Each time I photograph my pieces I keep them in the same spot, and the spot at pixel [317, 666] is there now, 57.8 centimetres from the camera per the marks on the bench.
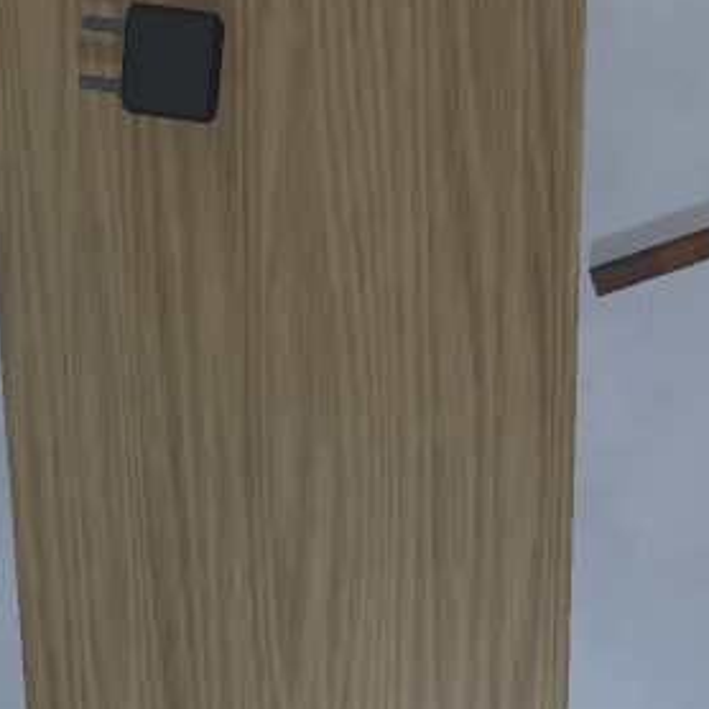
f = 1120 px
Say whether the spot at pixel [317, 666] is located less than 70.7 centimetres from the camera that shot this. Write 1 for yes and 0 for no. 1
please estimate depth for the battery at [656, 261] The range from the camera to the battery at [656, 261] is 52.5 centimetres.
